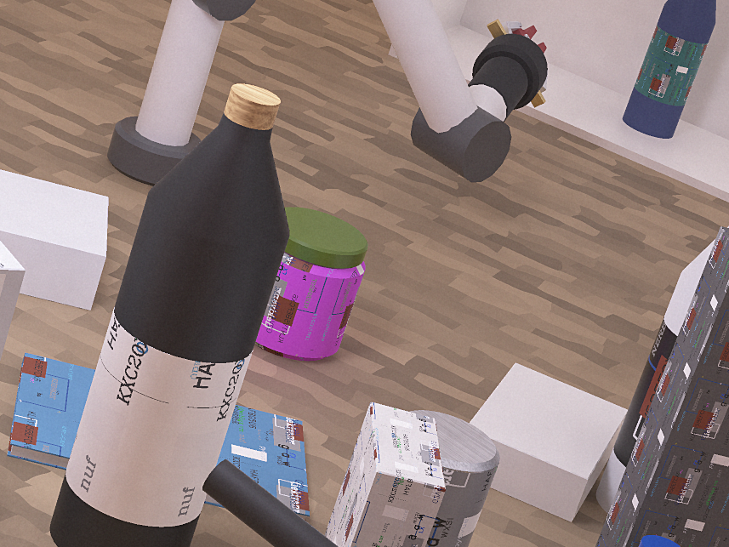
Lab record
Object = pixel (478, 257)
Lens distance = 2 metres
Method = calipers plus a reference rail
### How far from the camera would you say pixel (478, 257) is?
Depth: 2 metres.

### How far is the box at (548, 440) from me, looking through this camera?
1.6 metres.

